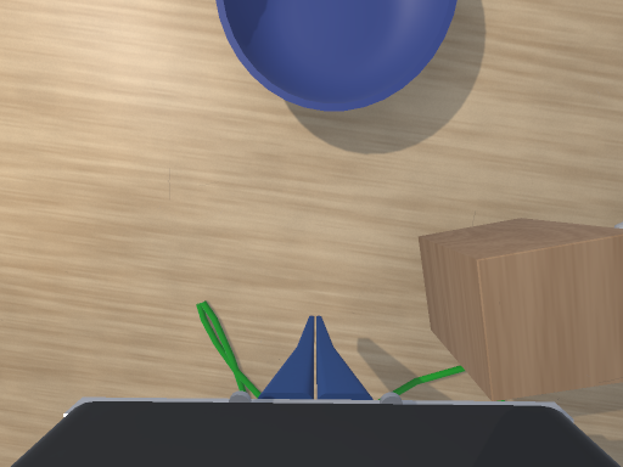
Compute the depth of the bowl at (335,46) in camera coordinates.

0.123 m

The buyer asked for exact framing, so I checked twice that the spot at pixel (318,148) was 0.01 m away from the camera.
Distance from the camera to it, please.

0.01 m can't be right. It looks like about 0.133 m.

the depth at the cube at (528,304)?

0.088 m

